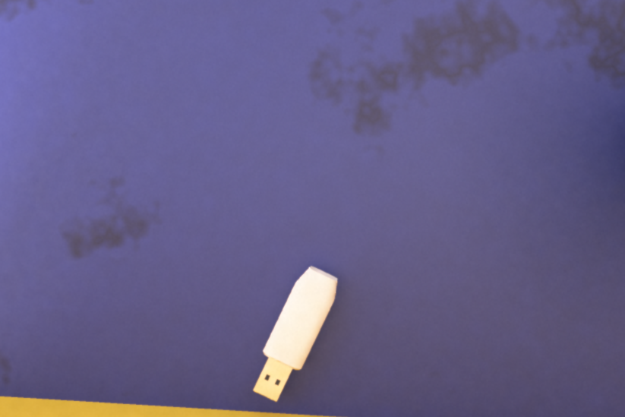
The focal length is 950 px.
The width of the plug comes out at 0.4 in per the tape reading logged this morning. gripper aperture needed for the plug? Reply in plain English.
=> 0.4 in wide.
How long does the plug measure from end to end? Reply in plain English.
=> 1.4 in end to end.
